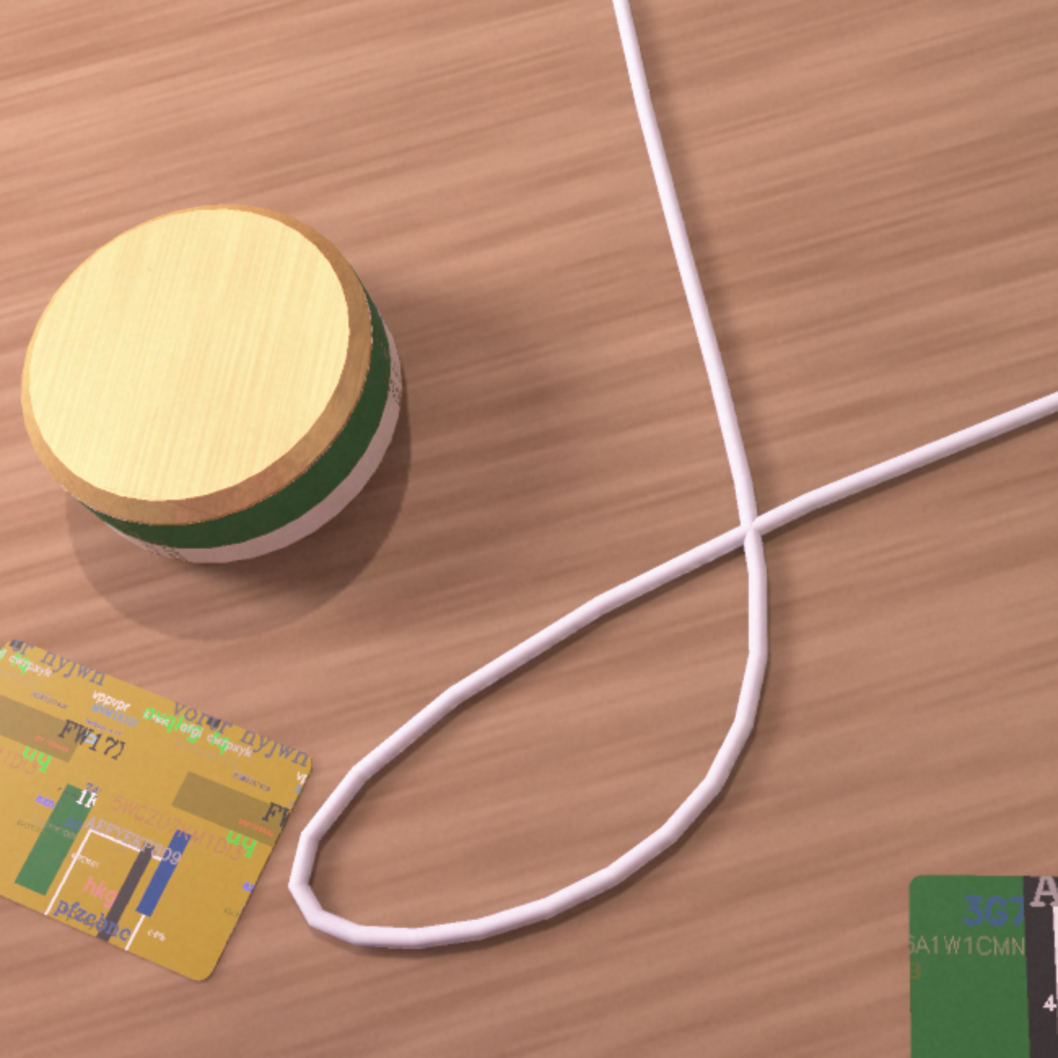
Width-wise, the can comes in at 0.09 metres.
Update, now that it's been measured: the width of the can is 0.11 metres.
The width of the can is 0.11 metres.
